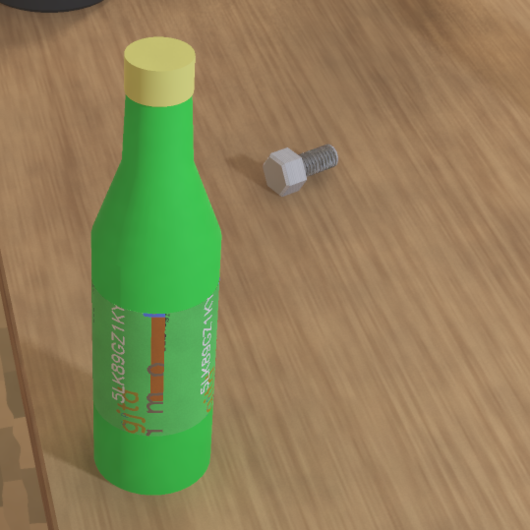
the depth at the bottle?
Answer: Measured from the camera, the bottle is 68.4 cm away.
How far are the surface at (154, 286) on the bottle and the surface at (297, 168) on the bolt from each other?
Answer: Straight-line distance, the surface at (154, 286) on the bottle to the surface at (297, 168) on the bolt: 30.6 cm.
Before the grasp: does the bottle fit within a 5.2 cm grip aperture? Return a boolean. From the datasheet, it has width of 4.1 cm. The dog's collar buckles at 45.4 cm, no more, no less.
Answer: true
